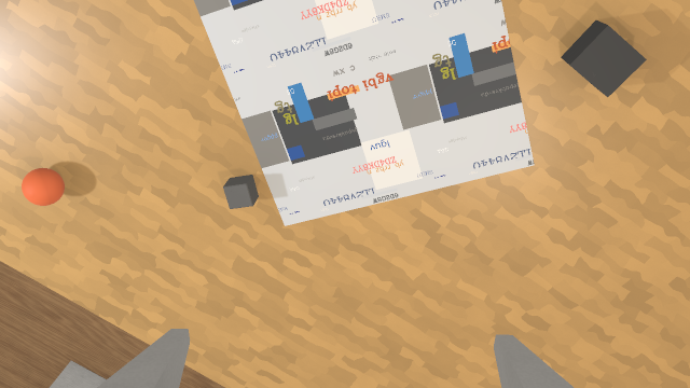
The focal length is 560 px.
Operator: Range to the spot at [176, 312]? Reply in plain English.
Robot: It's roughly 20.8 inches from the lens.
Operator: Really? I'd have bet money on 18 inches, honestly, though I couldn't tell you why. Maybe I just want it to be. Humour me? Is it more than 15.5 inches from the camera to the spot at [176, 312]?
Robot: yes
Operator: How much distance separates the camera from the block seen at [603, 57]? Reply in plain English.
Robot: 14.6 inches or so.
